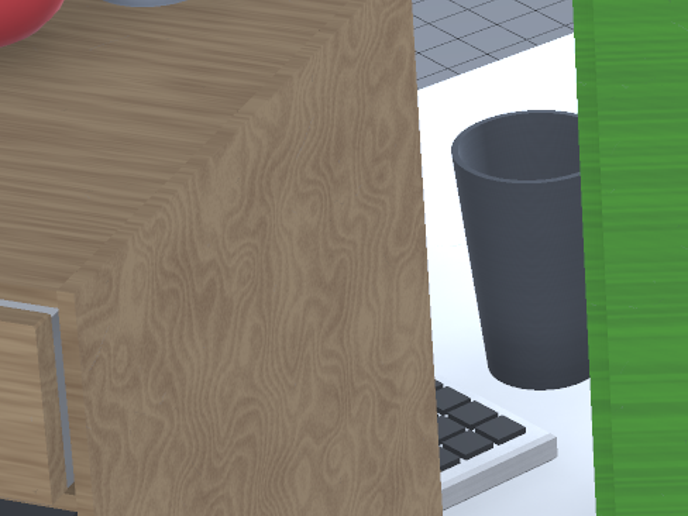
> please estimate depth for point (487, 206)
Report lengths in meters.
2.47
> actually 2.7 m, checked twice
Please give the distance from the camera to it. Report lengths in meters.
2.7
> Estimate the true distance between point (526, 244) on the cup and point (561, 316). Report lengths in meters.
0.05
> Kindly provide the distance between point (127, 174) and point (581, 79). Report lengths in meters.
0.18
